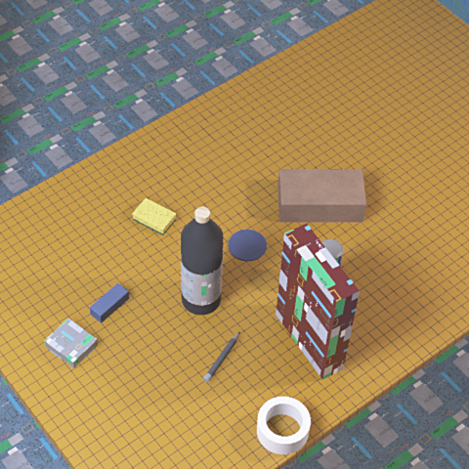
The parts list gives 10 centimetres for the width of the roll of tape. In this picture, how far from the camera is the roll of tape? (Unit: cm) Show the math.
Real size ≈ 10.0 cm (given)
Edge pixels: (257, 425), (309, 425)
Size in pixels = 309 - 257 = 52 px
Focal length ≈ 1170 px
Distance = focal length · real size / size in pixels = 1170 · 10.0 / 52 = 225.0 cm
